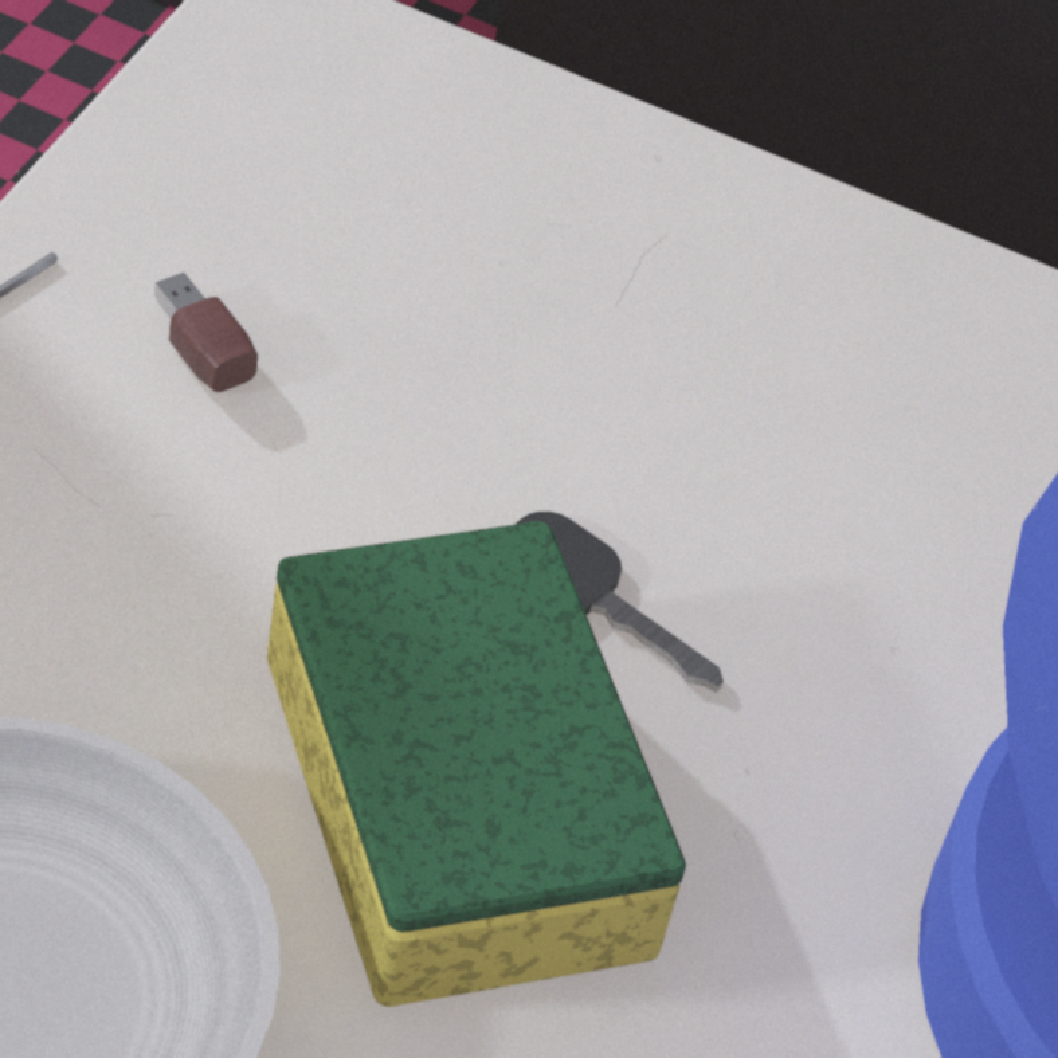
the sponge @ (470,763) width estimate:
0.066 meters
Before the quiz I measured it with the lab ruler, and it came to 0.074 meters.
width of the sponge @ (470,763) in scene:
0.074 meters
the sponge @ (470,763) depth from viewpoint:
0.696 meters
